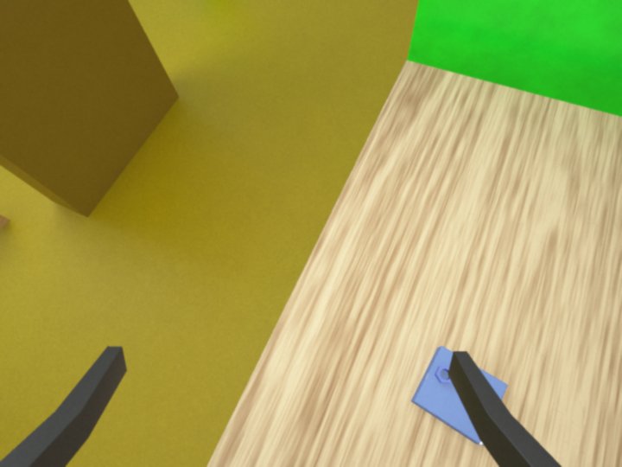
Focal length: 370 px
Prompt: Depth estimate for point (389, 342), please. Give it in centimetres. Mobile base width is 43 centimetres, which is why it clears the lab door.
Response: It's 43 centimetres away.

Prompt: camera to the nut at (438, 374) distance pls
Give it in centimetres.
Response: It's 38.3 centimetres away.

